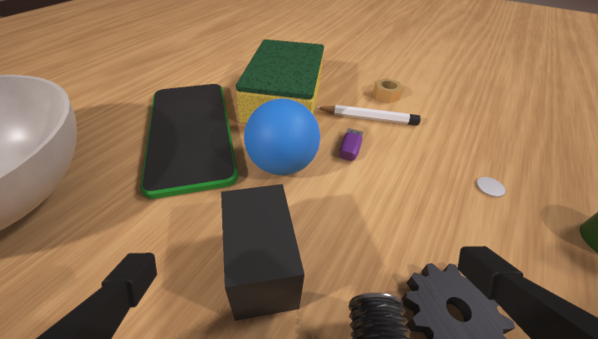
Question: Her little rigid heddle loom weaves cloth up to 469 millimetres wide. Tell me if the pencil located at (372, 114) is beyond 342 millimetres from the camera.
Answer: no

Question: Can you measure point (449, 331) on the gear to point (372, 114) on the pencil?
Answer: 186 millimetres

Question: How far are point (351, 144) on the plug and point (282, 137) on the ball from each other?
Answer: 77 millimetres

